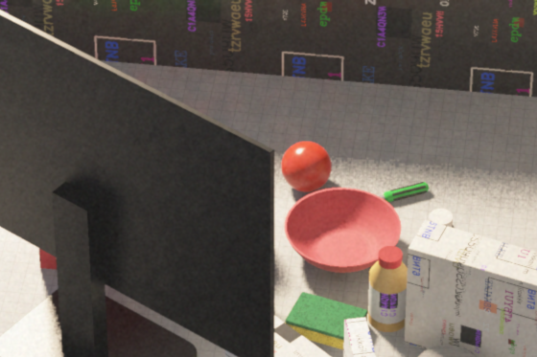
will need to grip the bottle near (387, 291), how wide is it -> 0.05 m
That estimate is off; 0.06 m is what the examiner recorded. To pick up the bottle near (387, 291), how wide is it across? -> 0.06 m
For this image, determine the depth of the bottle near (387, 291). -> 5.24 m
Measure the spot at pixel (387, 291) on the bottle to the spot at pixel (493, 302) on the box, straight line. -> 0.19 m
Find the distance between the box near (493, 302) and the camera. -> 5.14 m
